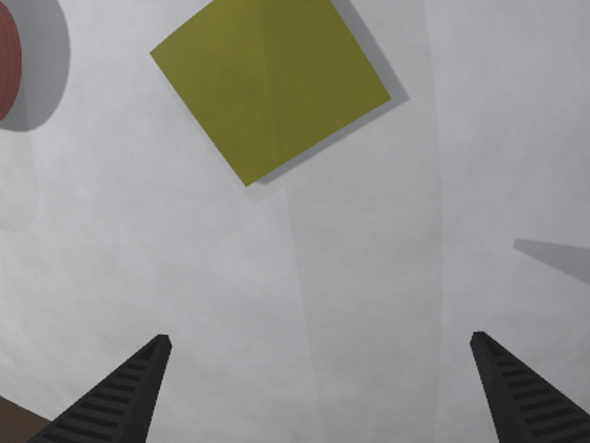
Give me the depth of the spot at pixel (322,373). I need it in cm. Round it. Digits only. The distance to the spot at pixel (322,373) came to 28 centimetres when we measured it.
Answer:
28
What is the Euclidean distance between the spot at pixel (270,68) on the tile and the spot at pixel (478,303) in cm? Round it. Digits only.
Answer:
20
